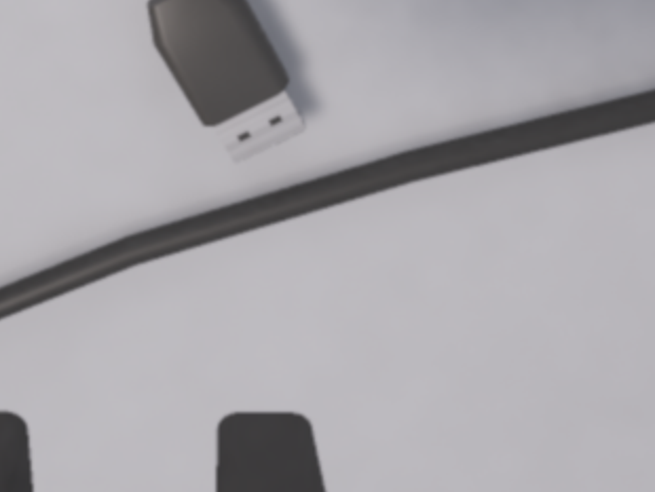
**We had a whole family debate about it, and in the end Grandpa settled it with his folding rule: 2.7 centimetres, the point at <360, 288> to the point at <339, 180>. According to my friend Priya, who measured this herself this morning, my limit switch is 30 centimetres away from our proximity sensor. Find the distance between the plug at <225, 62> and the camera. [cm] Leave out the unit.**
18.9

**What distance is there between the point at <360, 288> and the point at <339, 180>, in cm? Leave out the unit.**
2.7

